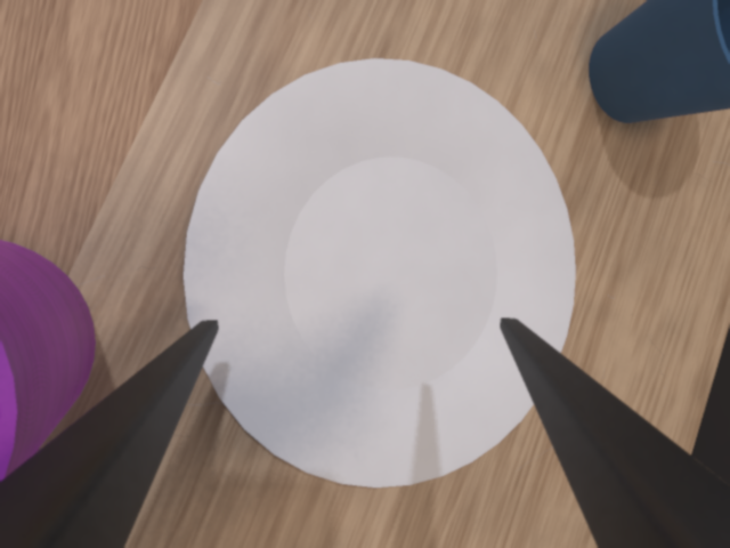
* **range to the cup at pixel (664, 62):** 26 cm.
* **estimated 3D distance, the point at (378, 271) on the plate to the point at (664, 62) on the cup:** 19 cm.
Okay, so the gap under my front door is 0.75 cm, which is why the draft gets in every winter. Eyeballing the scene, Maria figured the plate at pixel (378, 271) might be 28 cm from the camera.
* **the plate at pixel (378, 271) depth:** 26 cm.
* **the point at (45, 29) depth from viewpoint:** 21 cm.
